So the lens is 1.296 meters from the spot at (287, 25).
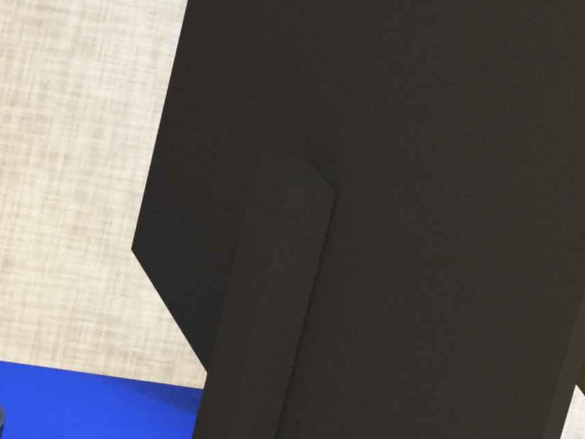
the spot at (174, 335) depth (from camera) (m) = 1.959
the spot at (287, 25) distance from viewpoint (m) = 1.296
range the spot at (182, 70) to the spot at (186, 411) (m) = 0.273
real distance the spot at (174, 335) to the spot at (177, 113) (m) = 0.516
